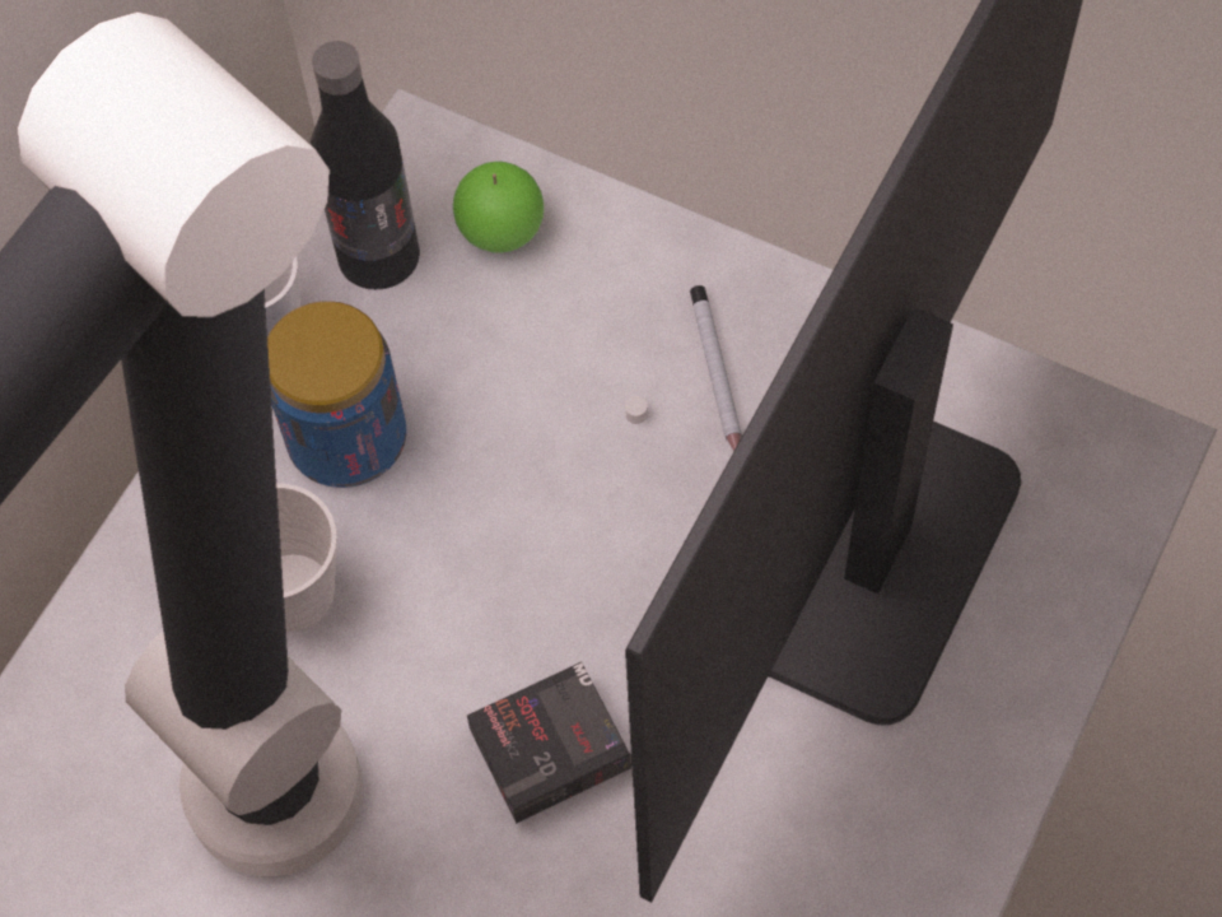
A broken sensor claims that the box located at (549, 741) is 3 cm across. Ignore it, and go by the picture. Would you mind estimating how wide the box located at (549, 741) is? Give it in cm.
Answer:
8 cm
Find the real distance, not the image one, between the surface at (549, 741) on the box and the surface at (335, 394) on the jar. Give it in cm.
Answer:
26 cm
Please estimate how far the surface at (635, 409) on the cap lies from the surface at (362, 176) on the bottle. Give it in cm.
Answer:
25 cm
